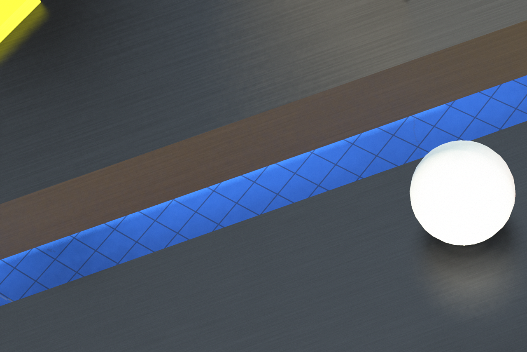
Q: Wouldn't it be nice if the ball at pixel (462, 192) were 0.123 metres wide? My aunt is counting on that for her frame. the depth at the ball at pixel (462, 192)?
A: Around 0.616 metres.
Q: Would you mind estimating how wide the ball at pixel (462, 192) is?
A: Around 0.042 metres.
